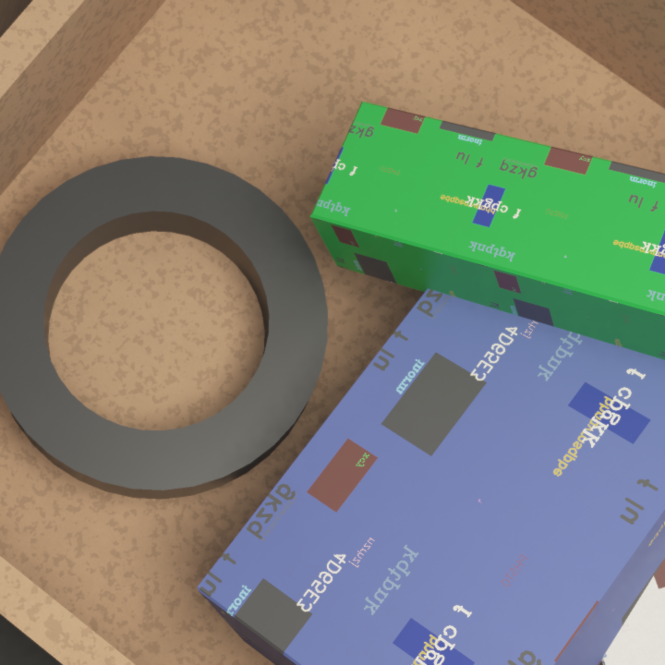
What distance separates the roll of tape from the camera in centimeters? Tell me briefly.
Approximately 53.9 cm.
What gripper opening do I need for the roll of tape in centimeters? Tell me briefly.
Maybe 11.5 cm.
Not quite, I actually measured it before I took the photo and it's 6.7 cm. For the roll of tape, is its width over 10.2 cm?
no
